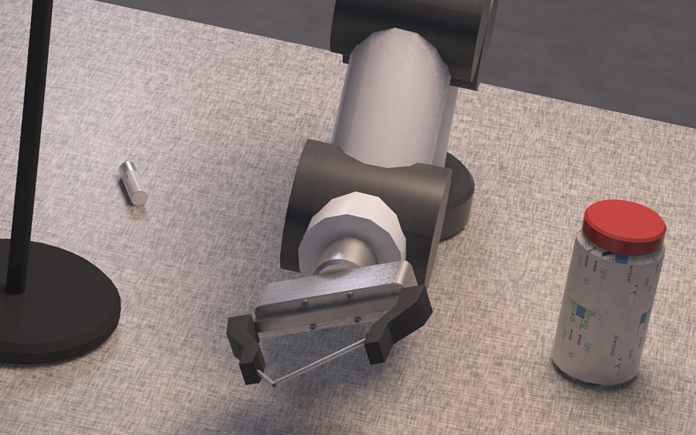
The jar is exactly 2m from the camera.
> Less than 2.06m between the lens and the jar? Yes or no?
yes
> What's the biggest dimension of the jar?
approx. 0.13m
